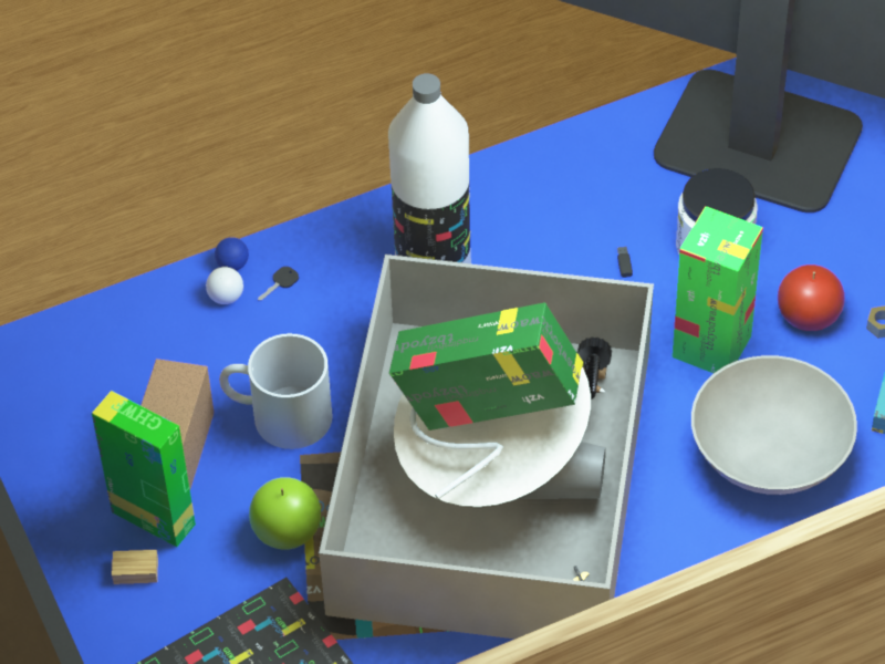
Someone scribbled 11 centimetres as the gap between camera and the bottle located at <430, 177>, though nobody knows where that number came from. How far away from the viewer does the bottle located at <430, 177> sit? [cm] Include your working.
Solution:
Real size: about 8.5 cm
Opposite edges: (390, 170), (468, 168)
Size in the image = sqrt((468 - 390)^2 + (170 - 168)^2) = 78 px
Focal length: about 2770 px
Distance = focal length * real size / size in the image = 2770 * 8.5 / 78 = 301.9 cm
